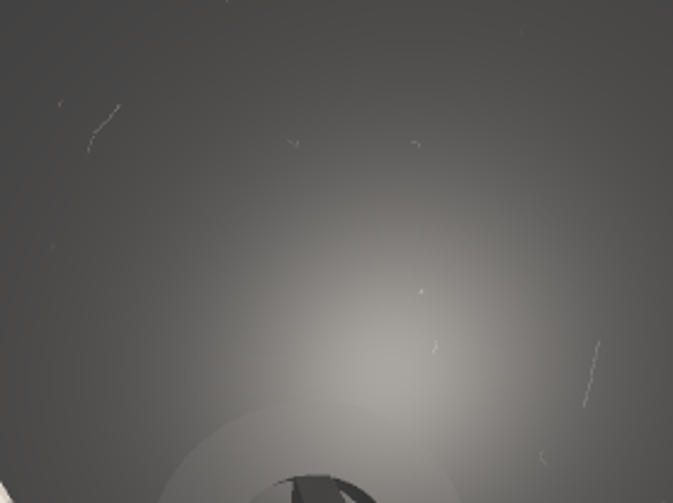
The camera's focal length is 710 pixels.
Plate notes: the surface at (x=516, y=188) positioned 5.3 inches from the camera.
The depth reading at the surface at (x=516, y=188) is 5.3 inches.
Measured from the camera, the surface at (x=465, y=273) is 5 inches away.
